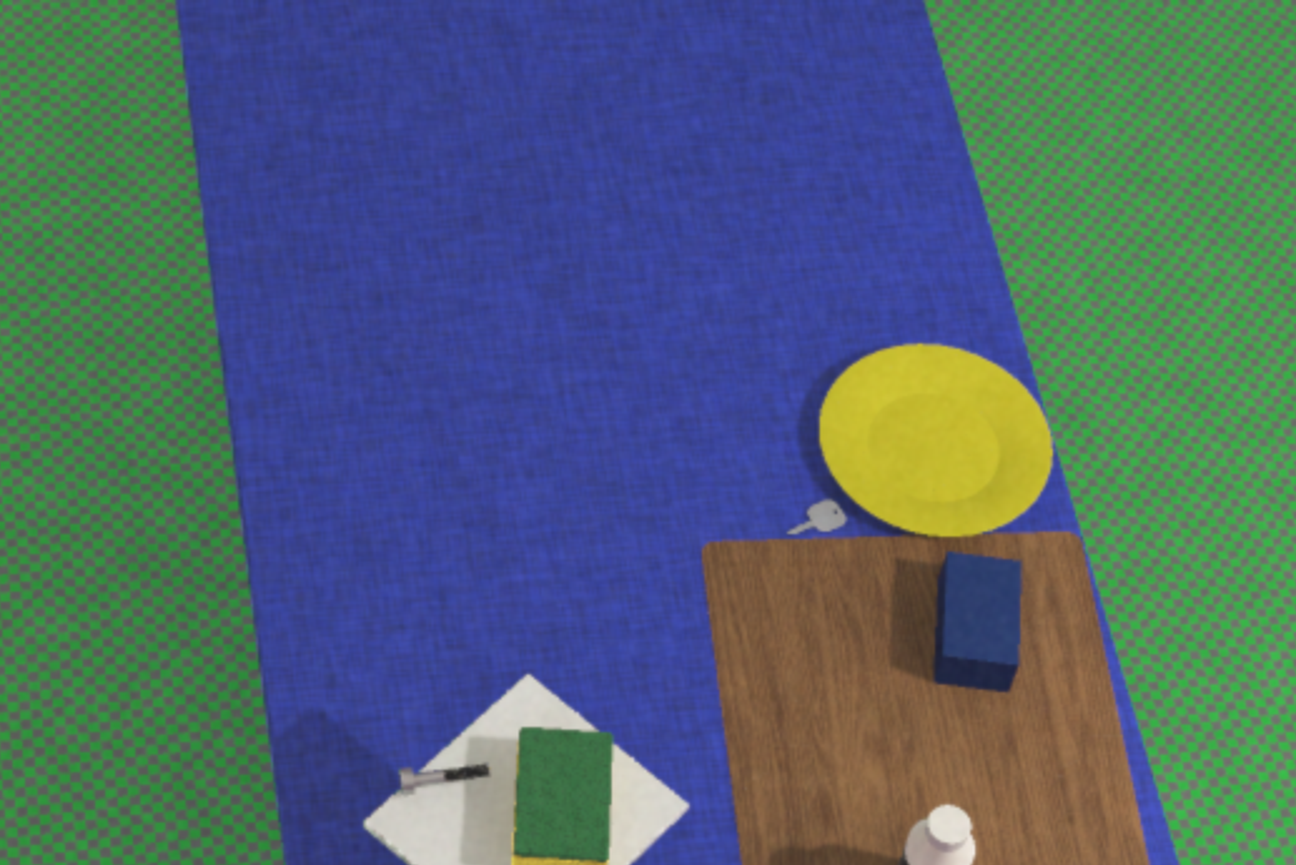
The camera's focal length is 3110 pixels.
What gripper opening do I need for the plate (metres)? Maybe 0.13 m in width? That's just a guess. about 0.18 m
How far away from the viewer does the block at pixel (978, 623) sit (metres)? about 2.32 m
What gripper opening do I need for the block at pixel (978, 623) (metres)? about 0.06 m
